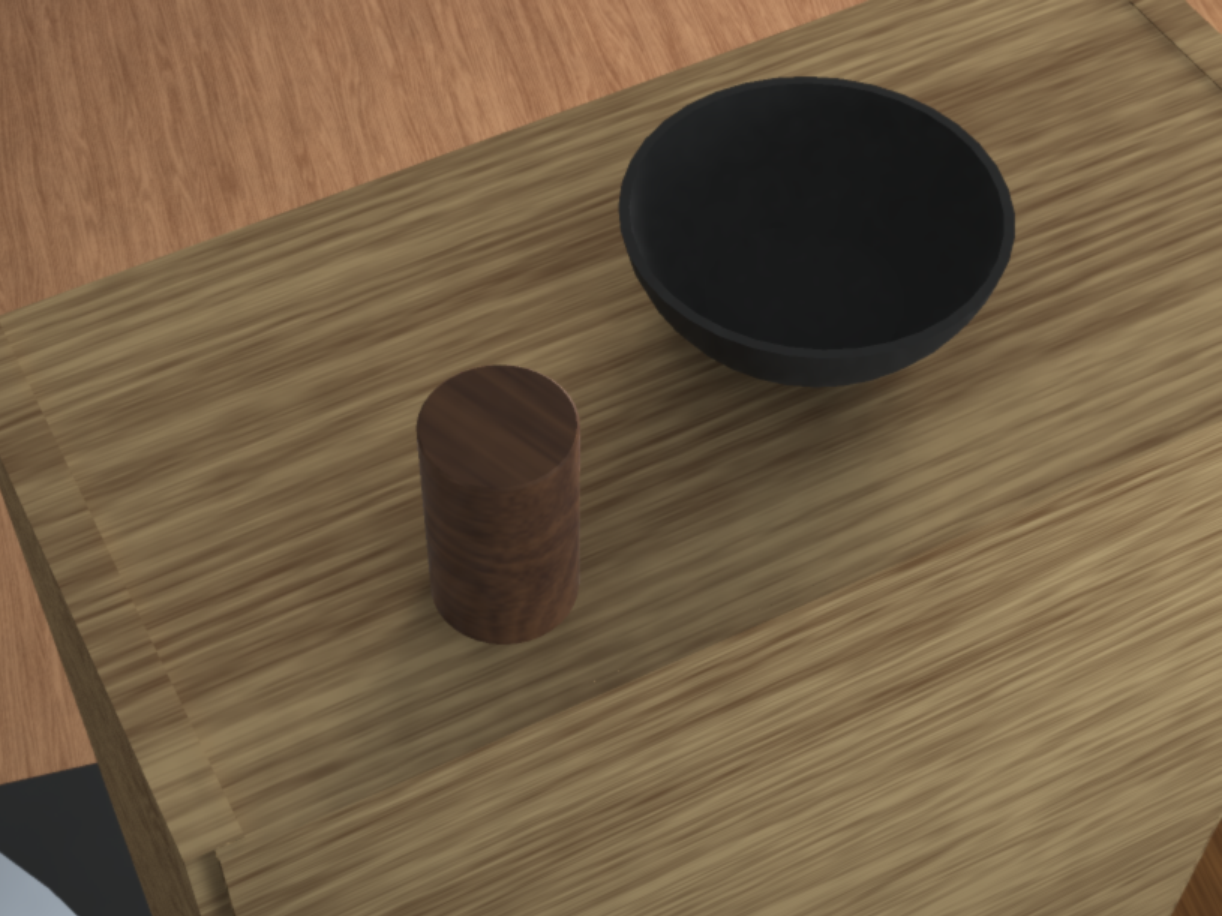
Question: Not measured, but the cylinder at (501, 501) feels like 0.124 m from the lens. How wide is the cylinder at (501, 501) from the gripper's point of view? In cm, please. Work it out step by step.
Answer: Distance ≈ 50.4 cm
Edge pixels: (423, 504), (579, 504)
Apparent size = 579 - 423 = 156 px
Focal length ≈ 2110 px
True size = distance * apparent size / focal length = 50.4 * 156 / 2110 = 3.7 cm
